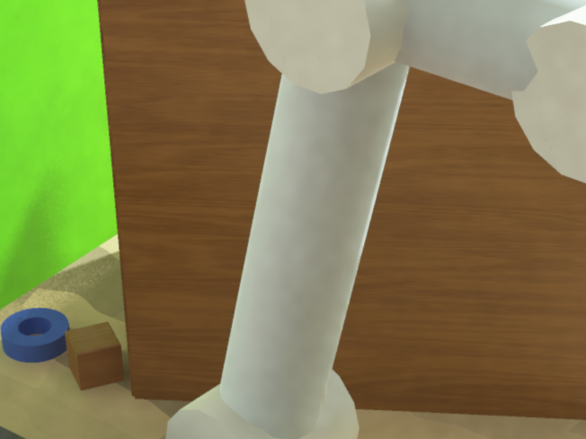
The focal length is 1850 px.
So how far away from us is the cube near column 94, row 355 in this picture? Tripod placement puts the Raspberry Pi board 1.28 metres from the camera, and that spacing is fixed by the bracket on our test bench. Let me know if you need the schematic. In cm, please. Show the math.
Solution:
Real size ≈ 4.9 cm
Edge pixels: (68, 361), (120, 350)
Size in pixels = √((120 − 68)² + (361 − 350)²) = 53 px
Distance = focal length × real size / size in pixels = 1850 × 4.9 / 53 = 171.0 cm
